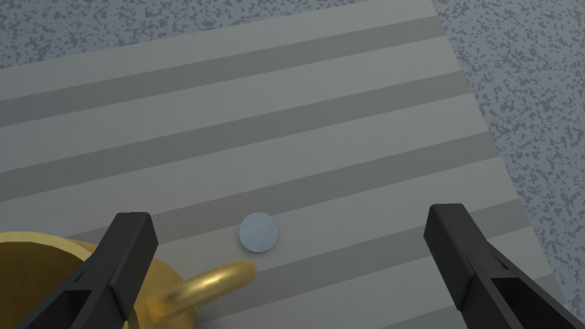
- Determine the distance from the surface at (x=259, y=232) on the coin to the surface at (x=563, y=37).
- About 249 millimetres
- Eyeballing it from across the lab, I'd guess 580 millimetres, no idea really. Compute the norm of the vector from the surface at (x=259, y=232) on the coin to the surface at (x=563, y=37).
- About 249 millimetres
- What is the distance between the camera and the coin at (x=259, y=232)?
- About 203 millimetres
